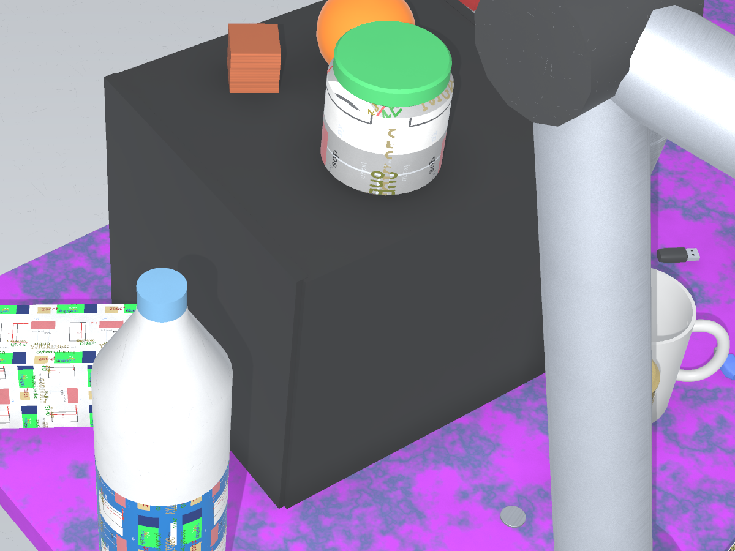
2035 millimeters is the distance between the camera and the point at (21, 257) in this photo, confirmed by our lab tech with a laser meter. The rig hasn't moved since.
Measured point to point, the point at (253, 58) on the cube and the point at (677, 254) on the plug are 367 millimeters apart.
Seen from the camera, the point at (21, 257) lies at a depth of 2035 millimeters.
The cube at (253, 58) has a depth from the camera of 904 millimeters.
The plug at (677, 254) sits 1122 millimeters from the camera.
